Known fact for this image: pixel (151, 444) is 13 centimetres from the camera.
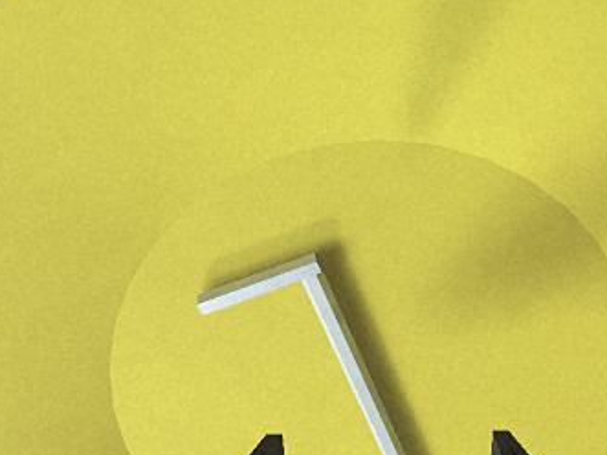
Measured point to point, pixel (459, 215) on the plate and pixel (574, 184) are 2 centimetres apart.
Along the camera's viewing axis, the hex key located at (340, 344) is 11 centimetres out.
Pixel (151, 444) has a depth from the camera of 13 centimetres.
